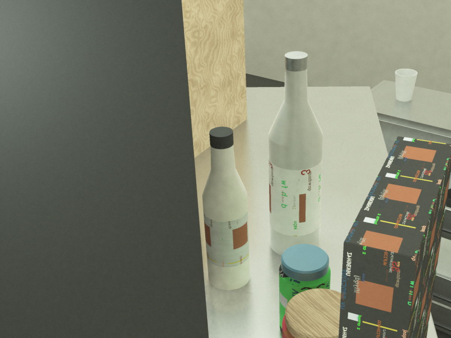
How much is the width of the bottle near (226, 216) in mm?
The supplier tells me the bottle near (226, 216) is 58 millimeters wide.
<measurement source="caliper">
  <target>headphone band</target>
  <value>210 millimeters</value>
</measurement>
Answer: 58 millimeters.
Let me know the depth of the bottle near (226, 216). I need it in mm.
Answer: ~825 millimeters.
